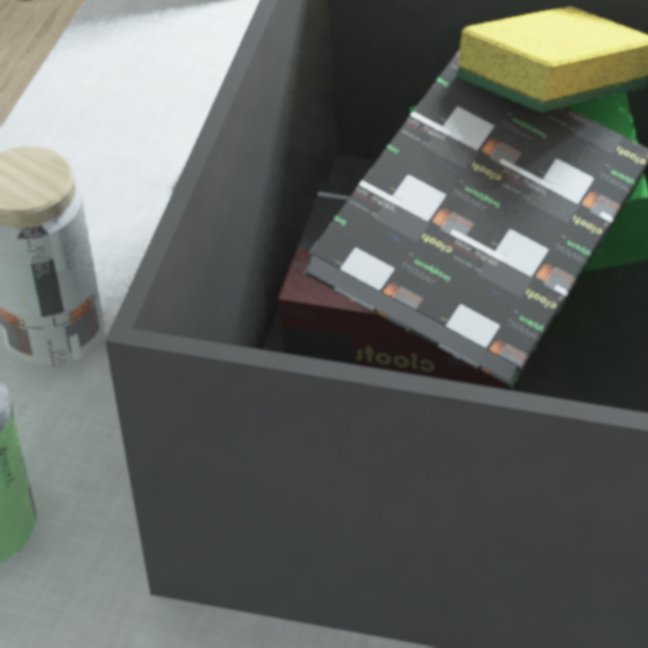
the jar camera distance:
4.6ft
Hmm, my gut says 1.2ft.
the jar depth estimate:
4.6ft
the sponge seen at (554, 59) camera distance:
4.3ft
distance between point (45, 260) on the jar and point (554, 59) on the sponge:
1.1ft
